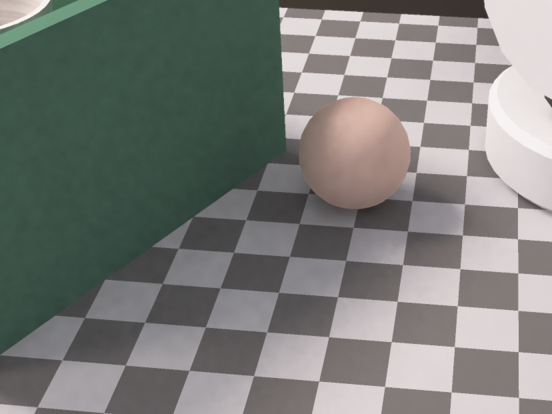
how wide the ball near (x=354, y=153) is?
The ball near (x=354, y=153) has a width of 5.1 cm.
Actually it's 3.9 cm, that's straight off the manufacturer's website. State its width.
The width of the ball near (x=354, y=153) is 3.9 cm.
